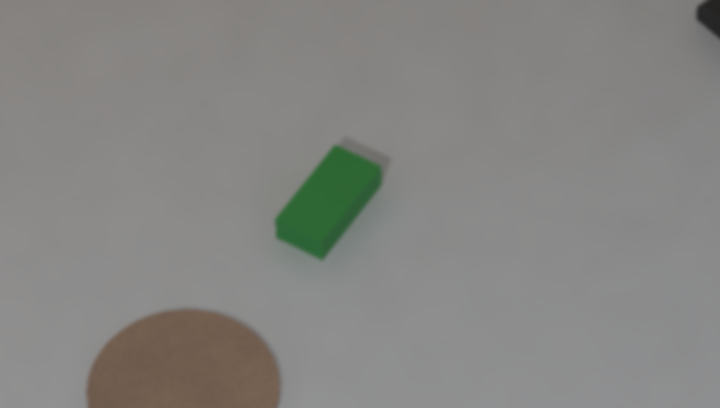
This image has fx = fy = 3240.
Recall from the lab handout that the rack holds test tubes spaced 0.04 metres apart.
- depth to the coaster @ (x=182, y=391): 1.67 metres
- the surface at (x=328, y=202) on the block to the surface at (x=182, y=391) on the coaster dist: 0.14 metres
